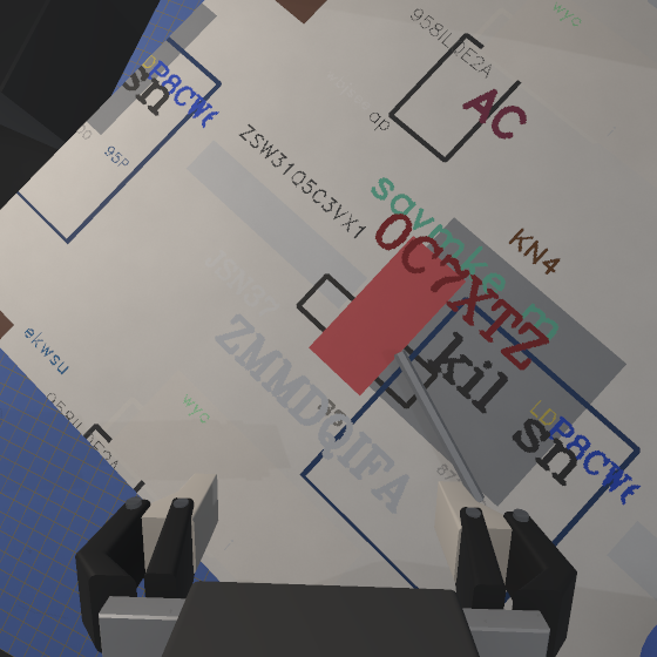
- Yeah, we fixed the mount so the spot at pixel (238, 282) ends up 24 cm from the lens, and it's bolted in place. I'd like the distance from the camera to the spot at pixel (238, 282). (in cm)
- 24 cm
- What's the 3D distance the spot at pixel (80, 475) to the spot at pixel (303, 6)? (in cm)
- 32 cm
